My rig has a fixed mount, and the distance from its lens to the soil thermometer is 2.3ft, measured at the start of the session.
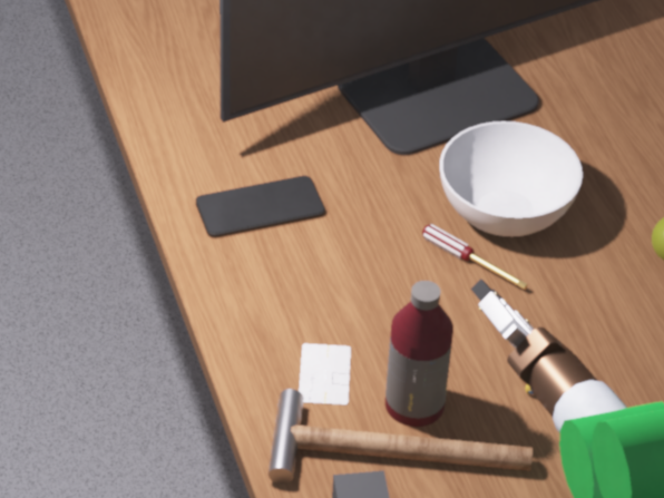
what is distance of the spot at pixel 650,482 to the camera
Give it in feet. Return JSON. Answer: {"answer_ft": 4.9}
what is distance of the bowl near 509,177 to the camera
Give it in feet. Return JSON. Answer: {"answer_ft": 8}
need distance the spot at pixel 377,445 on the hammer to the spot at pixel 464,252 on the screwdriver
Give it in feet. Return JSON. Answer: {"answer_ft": 1}
